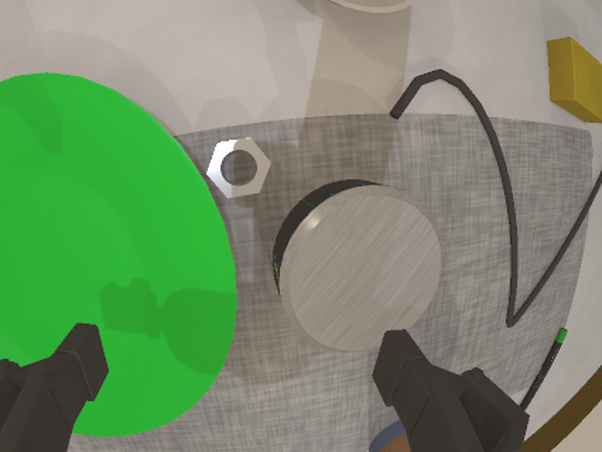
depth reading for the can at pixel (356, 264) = 139 millimetres.
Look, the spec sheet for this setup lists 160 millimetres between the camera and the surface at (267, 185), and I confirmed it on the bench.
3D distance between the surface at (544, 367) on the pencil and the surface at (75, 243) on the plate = 430 millimetres.
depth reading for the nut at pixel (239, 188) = 144 millimetres.
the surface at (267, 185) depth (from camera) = 160 millimetres.
